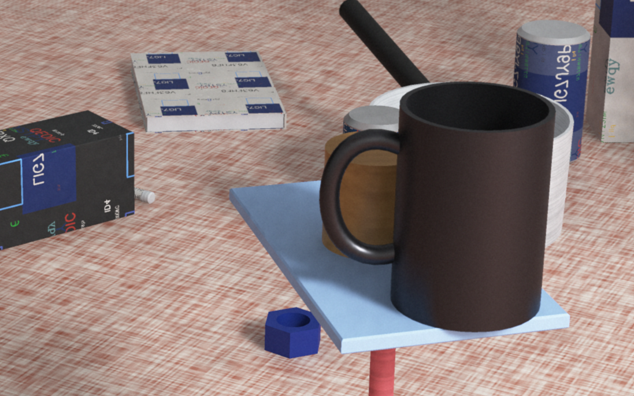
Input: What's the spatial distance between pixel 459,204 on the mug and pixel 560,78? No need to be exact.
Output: 0.85 meters
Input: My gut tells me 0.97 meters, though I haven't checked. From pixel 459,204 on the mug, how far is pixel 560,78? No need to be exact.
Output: 0.85 meters
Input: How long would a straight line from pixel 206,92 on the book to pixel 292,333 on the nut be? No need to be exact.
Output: 0.54 meters
